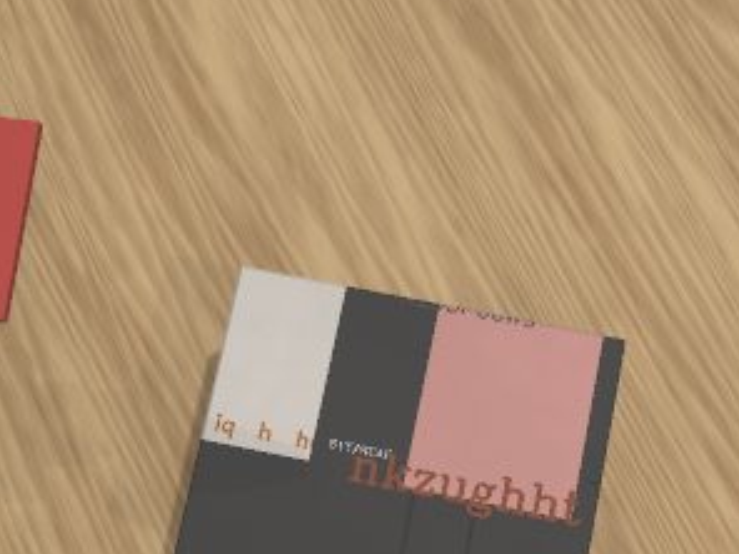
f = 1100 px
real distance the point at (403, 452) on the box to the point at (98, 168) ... 0.16 m
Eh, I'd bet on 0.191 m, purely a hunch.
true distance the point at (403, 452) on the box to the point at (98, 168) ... 0.16 m
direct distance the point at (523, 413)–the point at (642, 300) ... 0.09 m
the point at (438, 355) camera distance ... 0.296 m
